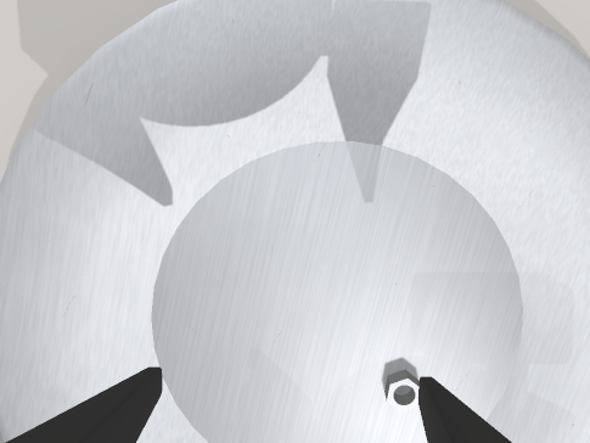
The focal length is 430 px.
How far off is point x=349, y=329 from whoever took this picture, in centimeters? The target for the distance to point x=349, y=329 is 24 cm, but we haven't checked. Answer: 17 cm.
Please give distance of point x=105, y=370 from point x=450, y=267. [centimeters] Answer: 14 cm.
